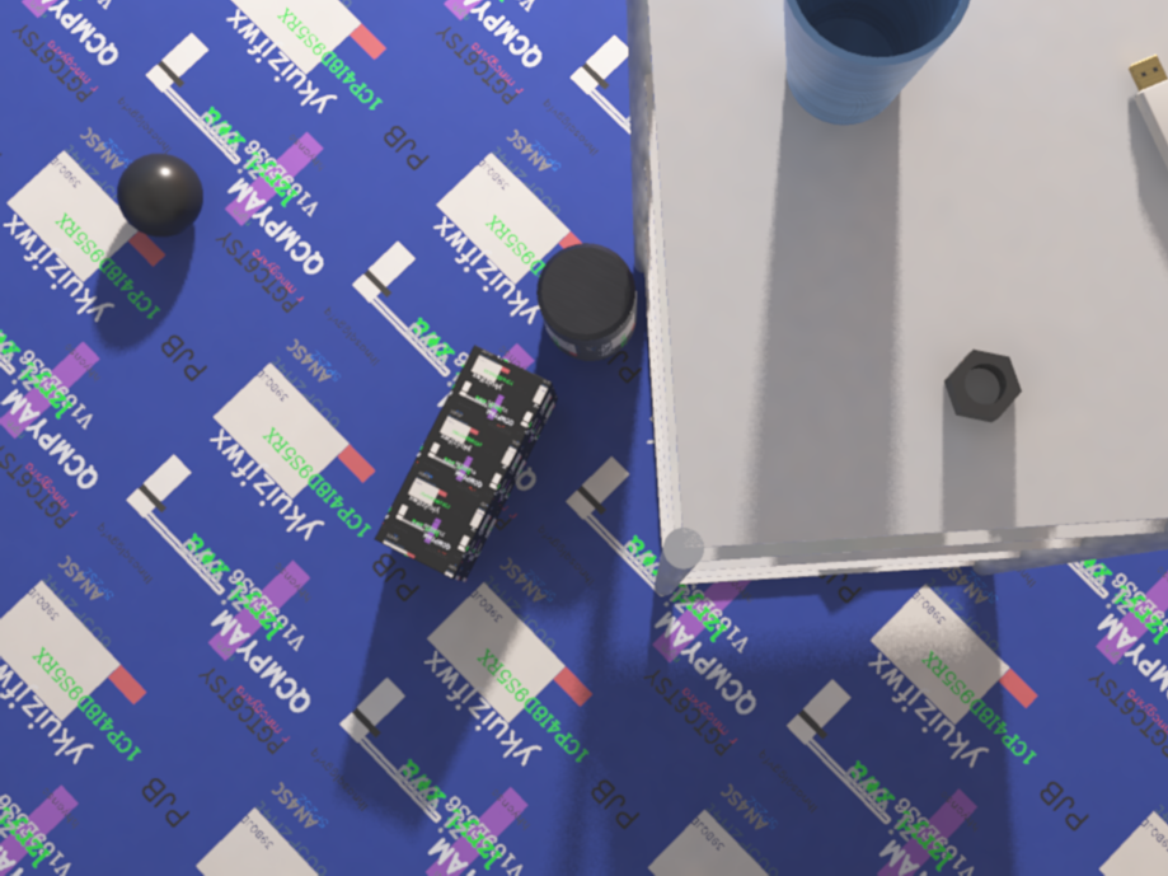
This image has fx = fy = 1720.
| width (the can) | 0.07 m |
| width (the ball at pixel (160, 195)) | 0.06 m |
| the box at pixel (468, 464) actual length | 0.16 m |
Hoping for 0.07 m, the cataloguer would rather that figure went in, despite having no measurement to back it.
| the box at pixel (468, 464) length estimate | 0.16 m |
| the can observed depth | 1.28 m |
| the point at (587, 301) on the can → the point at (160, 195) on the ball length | 0.35 m |
